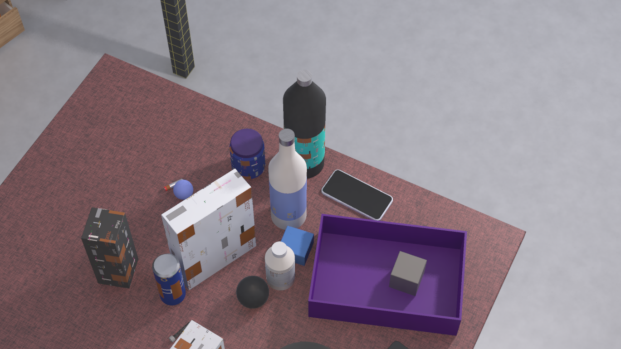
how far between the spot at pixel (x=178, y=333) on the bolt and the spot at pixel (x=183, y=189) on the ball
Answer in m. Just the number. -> 0.32
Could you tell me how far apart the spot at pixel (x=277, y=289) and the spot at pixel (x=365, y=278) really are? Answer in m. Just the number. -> 0.18
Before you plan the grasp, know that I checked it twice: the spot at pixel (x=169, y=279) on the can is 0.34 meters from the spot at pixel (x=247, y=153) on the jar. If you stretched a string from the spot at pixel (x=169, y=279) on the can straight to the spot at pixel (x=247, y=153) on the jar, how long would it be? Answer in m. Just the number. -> 0.34
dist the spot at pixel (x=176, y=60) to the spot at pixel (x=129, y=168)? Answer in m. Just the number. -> 1.31
